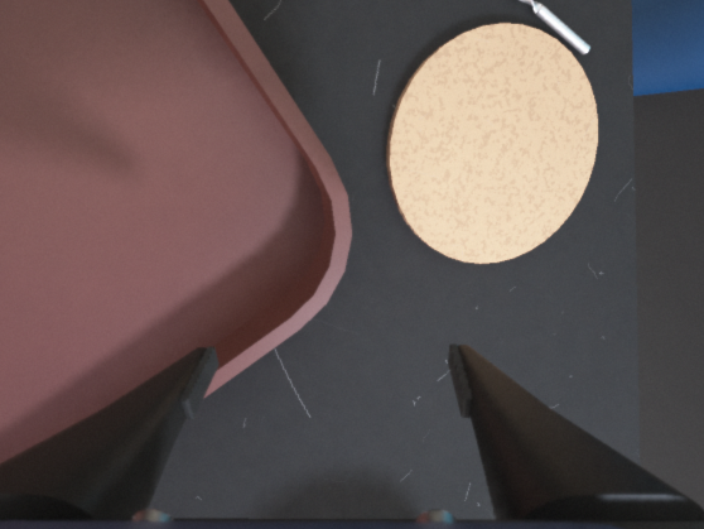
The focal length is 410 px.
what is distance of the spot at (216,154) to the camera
0.132 m

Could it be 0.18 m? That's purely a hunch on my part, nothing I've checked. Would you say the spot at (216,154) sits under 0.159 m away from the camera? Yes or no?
yes

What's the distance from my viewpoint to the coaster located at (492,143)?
0.15 m

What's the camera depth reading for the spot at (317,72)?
0.134 m

